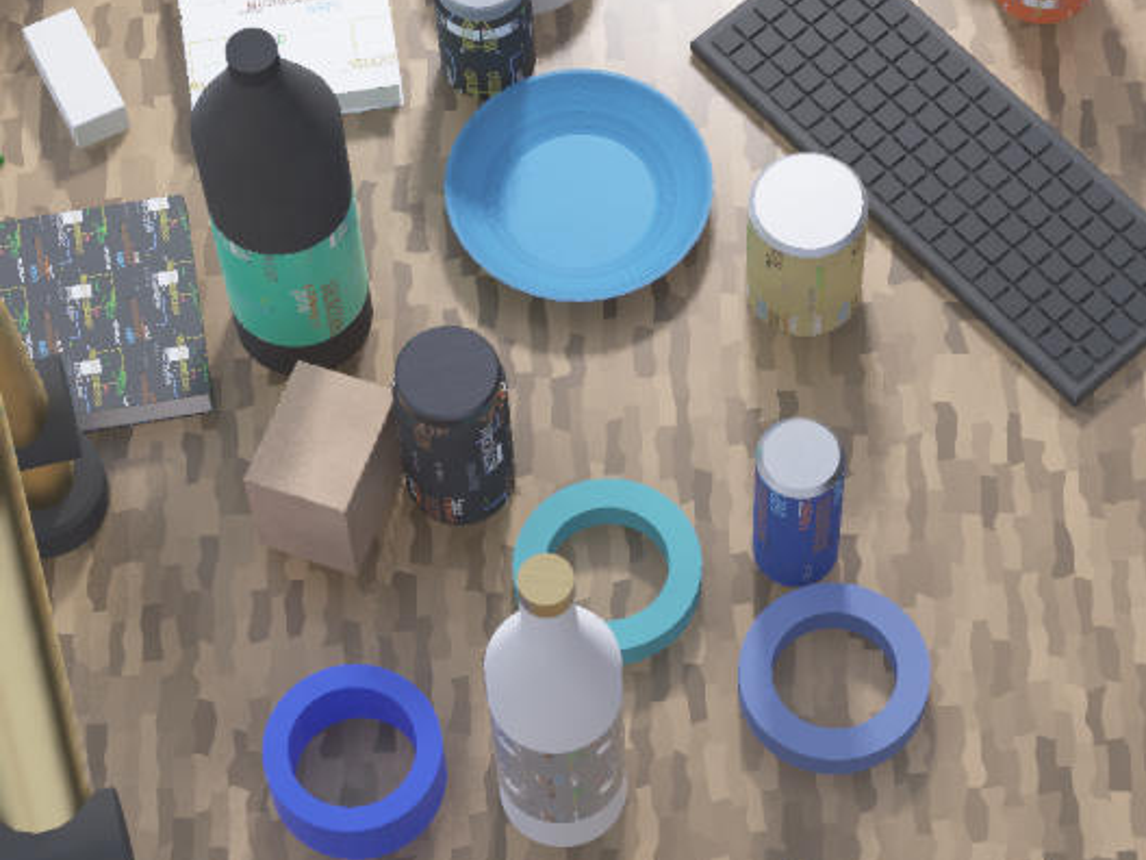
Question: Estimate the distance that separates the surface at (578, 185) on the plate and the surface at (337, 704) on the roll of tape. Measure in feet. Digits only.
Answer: 1.3

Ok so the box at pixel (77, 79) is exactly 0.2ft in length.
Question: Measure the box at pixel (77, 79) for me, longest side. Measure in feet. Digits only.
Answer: 0.2

